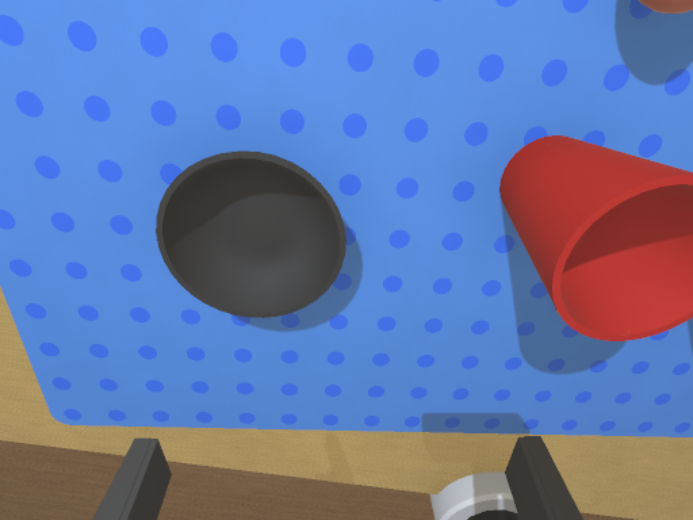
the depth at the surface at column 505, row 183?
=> 22.1 centimeters.
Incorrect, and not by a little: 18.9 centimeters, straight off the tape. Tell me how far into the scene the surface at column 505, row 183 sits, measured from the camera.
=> 18.9 centimeters.
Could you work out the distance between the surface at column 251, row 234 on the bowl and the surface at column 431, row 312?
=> 10.3 centimeters.
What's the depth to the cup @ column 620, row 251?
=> 17.2 centimeters.
